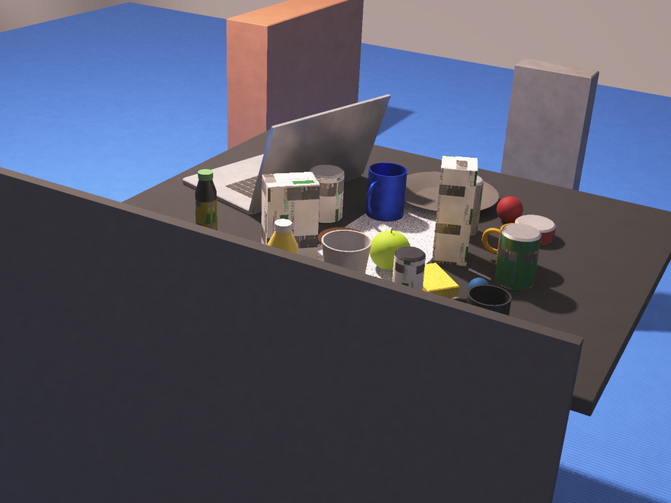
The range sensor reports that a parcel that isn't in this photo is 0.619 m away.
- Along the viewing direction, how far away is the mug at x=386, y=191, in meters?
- 1.953 m.
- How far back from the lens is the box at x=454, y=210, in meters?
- Its depth is about 1.762 m.
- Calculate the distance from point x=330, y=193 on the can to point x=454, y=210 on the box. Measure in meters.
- Straight line: 0.292 m.
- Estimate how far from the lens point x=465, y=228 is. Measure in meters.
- Close to 1.775 m.
